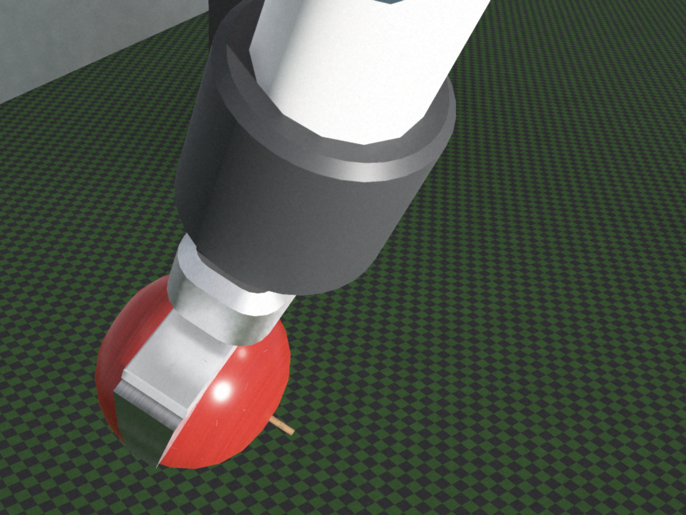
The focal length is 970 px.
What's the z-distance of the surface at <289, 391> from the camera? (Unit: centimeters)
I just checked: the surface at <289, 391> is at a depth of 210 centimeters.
210 centimeters
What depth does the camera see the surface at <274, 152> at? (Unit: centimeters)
21.3 centimeters
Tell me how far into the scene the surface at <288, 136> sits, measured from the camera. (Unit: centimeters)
21.2 centimeters
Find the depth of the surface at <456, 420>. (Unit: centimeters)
205.2 centimeters
